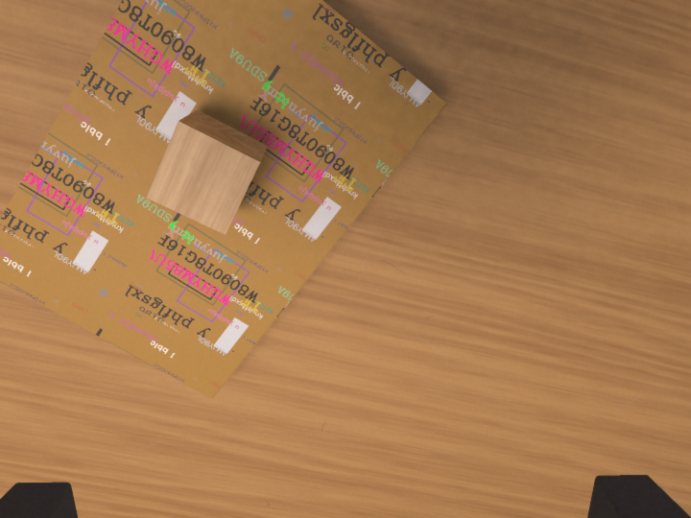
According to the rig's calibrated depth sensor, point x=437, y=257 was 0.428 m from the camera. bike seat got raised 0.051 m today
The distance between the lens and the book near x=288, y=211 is 0.377 m.
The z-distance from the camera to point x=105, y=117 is 0.347 m.
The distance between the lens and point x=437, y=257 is 0.428 m.
